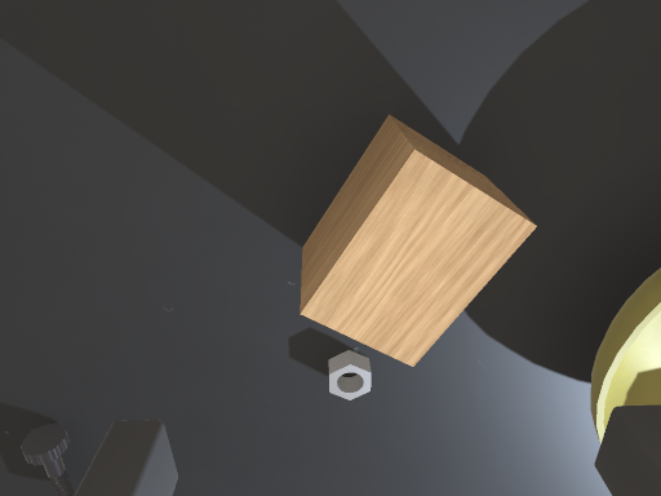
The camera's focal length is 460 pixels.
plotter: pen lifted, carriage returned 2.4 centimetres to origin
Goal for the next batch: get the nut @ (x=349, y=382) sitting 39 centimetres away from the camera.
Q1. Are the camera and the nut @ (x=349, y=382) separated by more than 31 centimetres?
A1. nope

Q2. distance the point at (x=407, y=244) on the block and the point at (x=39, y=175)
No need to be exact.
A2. about 14 centimetres

